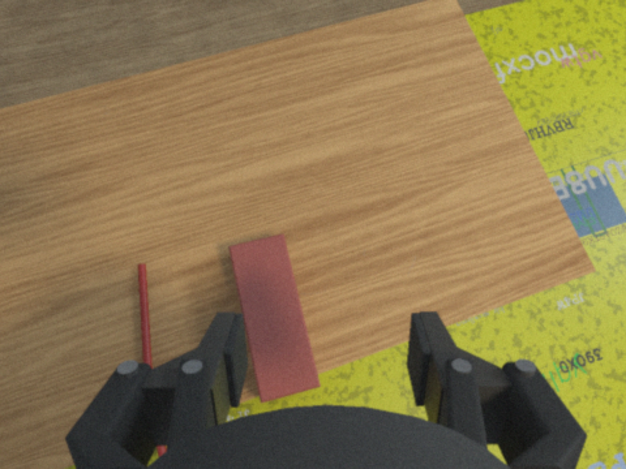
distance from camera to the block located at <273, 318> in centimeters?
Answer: 25.9
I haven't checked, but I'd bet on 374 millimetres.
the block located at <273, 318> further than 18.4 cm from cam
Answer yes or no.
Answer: yes
